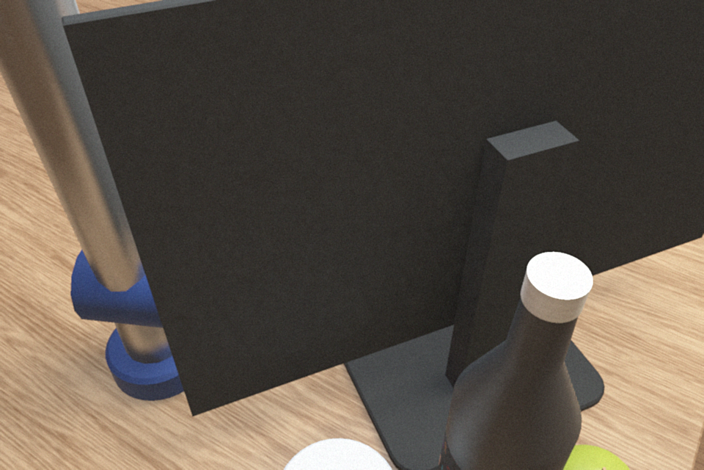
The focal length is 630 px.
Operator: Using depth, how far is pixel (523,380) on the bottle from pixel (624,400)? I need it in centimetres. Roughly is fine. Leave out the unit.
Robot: 32
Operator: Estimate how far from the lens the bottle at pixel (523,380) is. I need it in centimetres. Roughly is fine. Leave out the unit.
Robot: 33
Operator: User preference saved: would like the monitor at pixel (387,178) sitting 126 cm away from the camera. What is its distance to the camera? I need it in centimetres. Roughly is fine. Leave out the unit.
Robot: 40
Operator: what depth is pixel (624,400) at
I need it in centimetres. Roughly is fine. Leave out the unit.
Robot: 59
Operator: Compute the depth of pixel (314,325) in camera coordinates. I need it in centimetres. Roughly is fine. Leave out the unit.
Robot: 47
